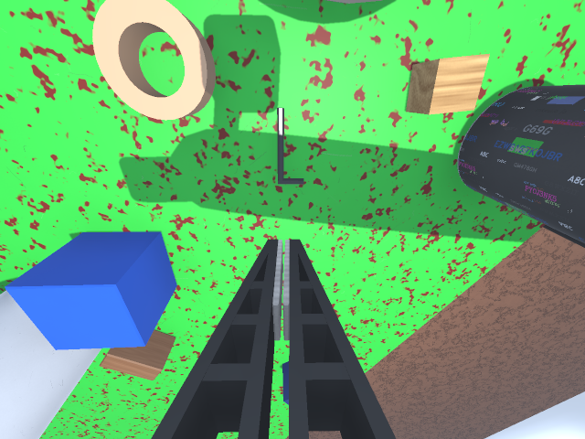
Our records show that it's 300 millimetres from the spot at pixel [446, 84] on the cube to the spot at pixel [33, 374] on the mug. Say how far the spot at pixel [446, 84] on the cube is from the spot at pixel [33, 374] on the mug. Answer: 300 millimetres
